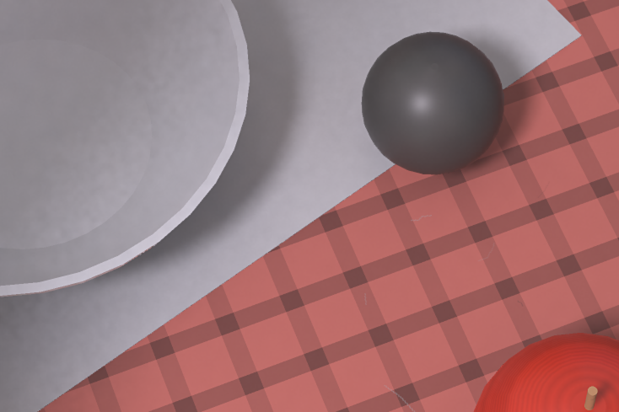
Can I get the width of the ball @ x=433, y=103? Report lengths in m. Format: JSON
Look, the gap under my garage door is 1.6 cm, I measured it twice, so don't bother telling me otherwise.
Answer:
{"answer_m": 0.042}
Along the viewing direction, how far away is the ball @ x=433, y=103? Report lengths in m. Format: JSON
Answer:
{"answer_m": 0.619}
